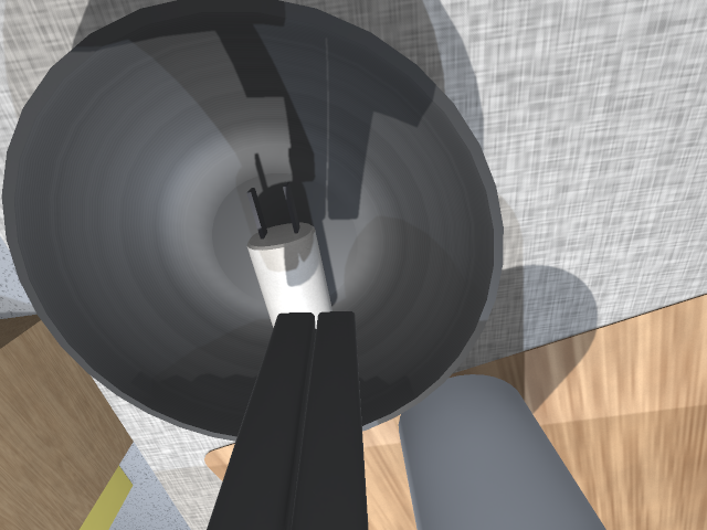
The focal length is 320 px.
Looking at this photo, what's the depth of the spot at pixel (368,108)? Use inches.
The depth is 3.9 inches.
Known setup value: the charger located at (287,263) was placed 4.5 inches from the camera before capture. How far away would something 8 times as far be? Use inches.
That would be 36 inches.
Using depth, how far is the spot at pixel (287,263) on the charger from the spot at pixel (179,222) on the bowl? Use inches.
I get 2.1 inches.
